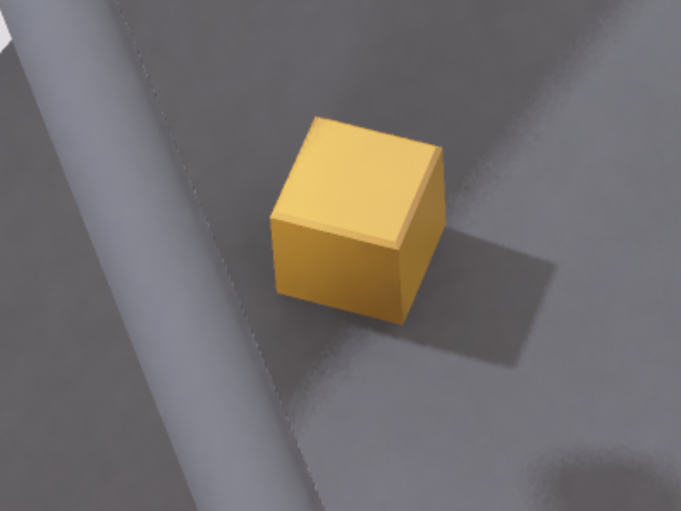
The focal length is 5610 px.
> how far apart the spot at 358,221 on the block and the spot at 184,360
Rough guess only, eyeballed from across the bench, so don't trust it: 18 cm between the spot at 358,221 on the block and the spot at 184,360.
14 cm.
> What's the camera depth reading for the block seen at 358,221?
118 cm.
